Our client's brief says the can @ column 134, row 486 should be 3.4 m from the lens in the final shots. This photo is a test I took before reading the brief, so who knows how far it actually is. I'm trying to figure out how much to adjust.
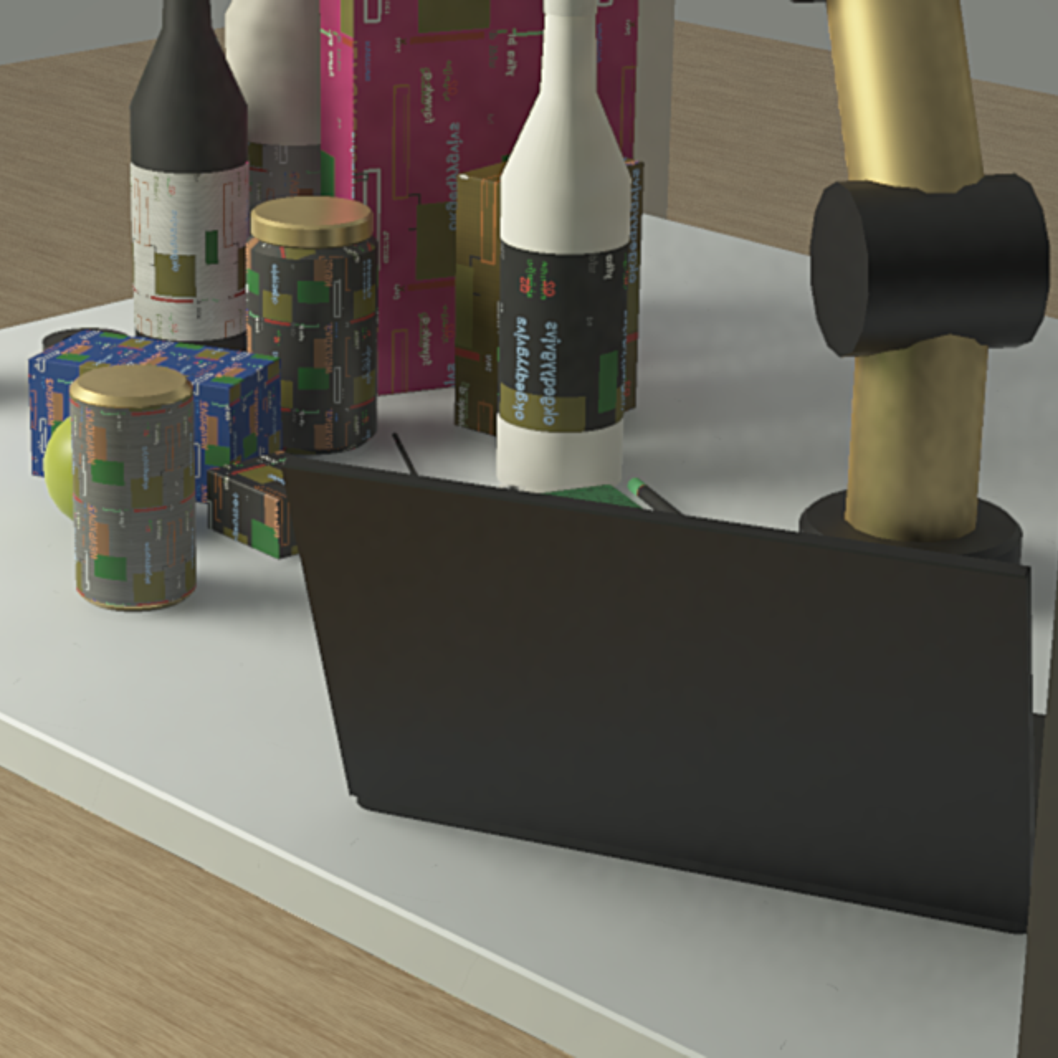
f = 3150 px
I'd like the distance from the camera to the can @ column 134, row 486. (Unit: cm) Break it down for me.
Physical span: about 6.4 cm
Endpoints: (72, 489), (193, 486)
Span in the image = sqrt((193 - 72)^2 + (489 - 486)^2) = 121 px
Distance from the camera = focal length * physical span / span in the image = 3150 * 6.4 / 121 = 166.6 cm
